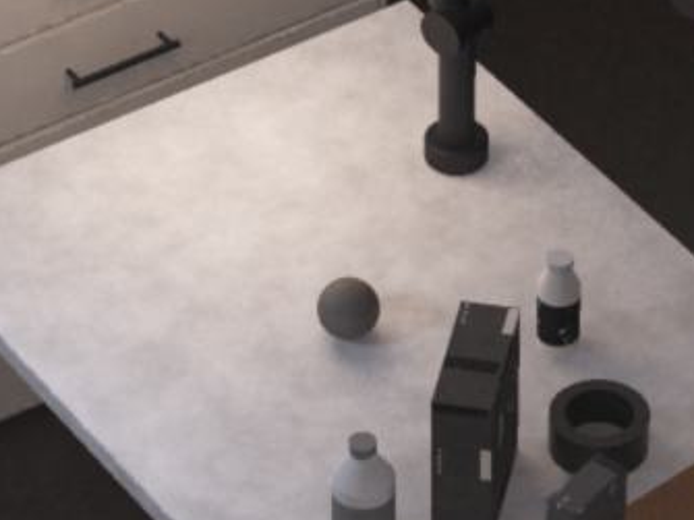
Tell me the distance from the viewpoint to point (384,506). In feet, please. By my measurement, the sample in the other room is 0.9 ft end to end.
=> About 16.6 ft.
